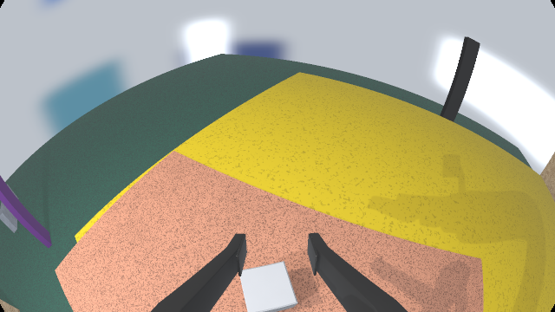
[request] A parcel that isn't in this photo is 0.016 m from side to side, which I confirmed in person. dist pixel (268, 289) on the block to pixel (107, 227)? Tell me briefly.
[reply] Somewhere around 0.295 m.
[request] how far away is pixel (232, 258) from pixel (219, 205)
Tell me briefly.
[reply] approx 0.214 m
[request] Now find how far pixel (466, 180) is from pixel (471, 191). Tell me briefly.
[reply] About 0.042 m apart.
